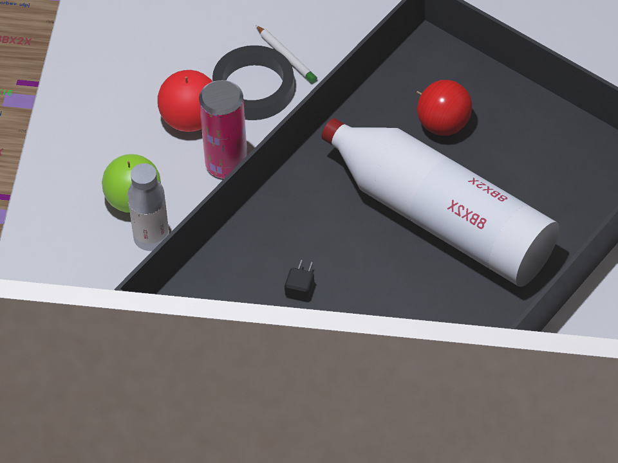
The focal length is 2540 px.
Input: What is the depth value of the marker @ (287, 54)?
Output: Seen from the camera, the marker @ (287, 54) lies at a depth of 10.6 feet.
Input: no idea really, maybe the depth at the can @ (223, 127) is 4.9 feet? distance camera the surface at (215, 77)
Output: Measured from the camera, the surface at (215, 77) is 10.4 feet away.
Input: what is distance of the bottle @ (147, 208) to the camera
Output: The camera sees the bottle @ (147, 208) at a depth of 9.8 feet.
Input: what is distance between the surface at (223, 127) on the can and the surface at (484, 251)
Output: As the crow flies, the surface at (223, 127) on the can to the surface at (484, 251) is 1.1 feet.
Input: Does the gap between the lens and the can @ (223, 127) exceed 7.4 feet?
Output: yes
